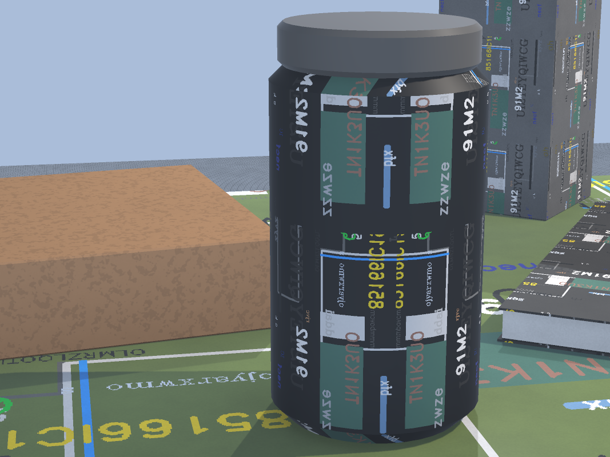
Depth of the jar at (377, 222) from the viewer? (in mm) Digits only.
414
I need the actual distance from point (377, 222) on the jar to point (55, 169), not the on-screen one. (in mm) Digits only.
4710
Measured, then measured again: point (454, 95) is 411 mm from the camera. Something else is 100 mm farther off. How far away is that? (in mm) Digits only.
511
